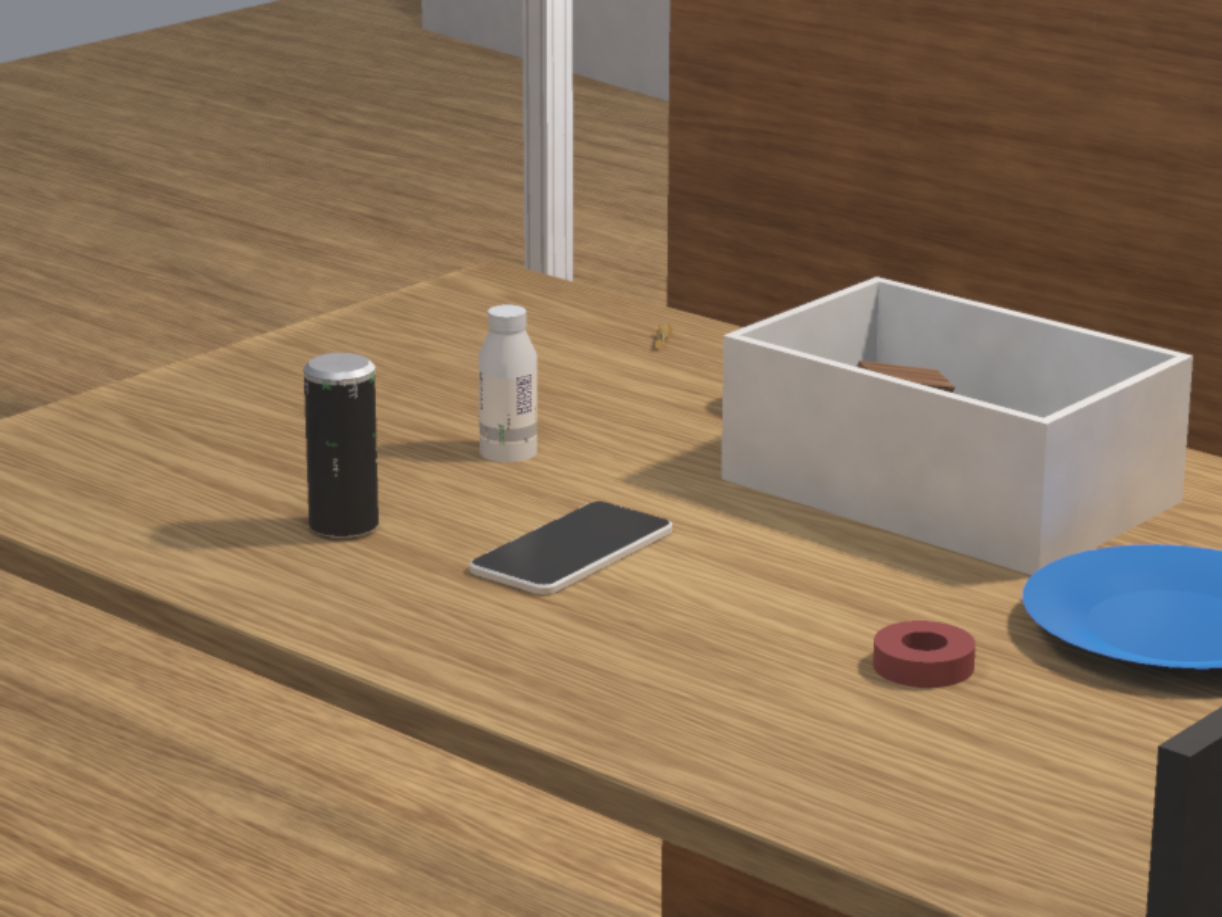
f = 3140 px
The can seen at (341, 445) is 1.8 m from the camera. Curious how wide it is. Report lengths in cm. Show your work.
Distance ≈ 180.0 cm (your figure)
Endpoints: (305, 447), (376, 446)
Span in pixels = √((376 − 305)² + (447 − 446)²) = 71 px
True span = distance × span in pixels ÷ focal length = 180.0 × 71 ÷ 3140 = 4.1 cm
